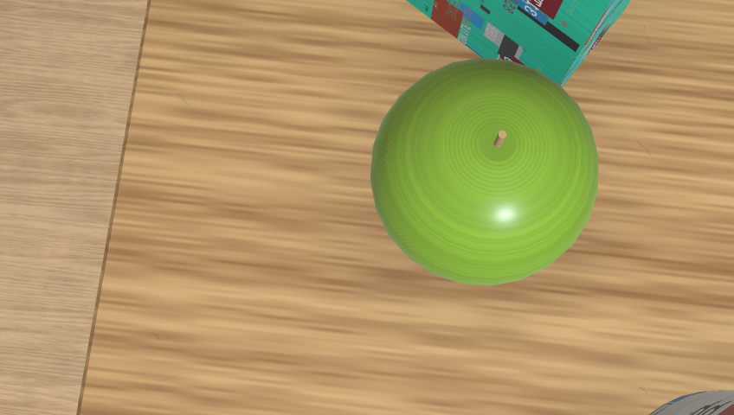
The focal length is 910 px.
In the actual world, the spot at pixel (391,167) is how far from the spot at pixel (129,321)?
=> From the spot at pixel (391,167) to the spot at pixel (129,321) it is 4.9 inches.
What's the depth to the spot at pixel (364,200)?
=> The spot at pixel (364,200) is at a depth of 14.1 inches.
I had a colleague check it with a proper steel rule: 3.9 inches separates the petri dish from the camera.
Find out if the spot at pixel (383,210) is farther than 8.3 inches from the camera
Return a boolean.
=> True
